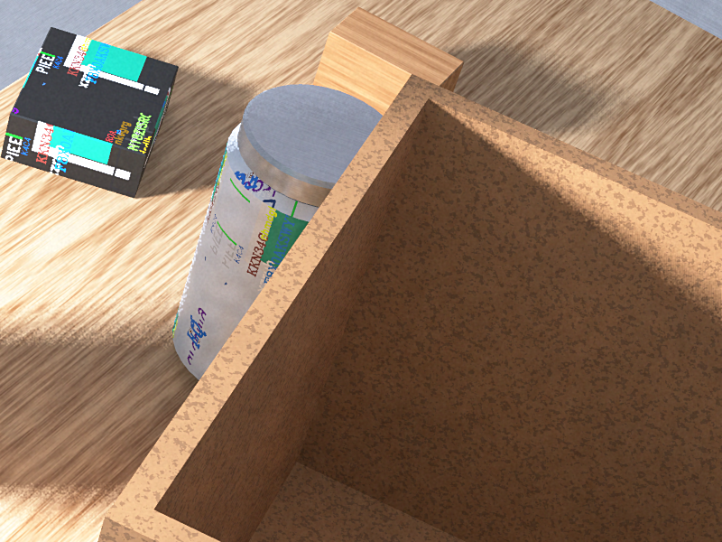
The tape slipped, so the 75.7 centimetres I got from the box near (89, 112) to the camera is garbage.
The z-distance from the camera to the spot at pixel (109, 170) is 115.2 centimetres.
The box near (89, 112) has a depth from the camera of 115.8 centimetres.
